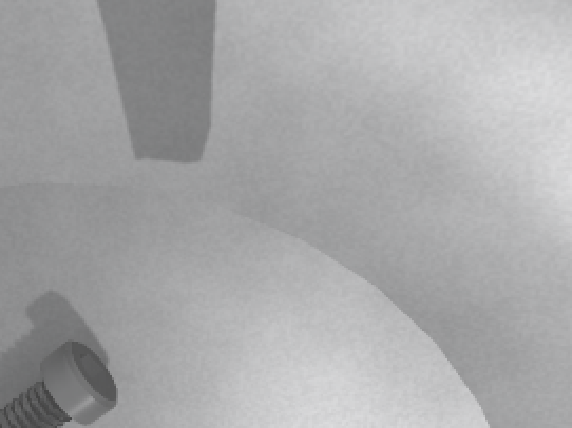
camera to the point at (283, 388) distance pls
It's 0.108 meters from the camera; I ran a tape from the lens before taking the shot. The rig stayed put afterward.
0.108 meters

